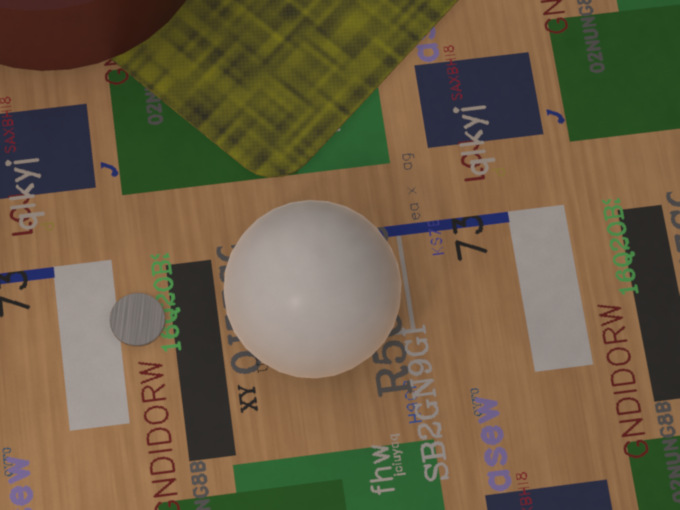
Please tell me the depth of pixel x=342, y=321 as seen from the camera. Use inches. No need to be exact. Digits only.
29

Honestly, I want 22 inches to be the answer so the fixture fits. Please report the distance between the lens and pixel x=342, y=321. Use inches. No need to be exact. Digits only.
29

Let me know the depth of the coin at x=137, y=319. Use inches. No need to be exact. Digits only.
31

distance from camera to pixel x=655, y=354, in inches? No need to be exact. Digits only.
31

